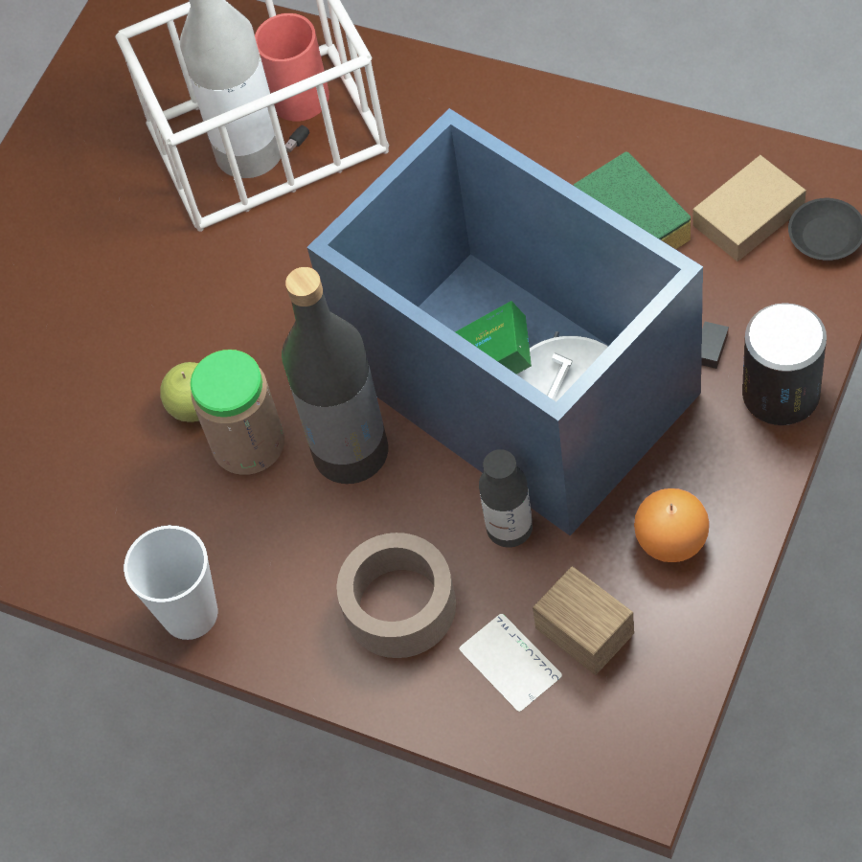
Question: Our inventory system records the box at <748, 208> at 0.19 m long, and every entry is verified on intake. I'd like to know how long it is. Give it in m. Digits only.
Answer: 0.19

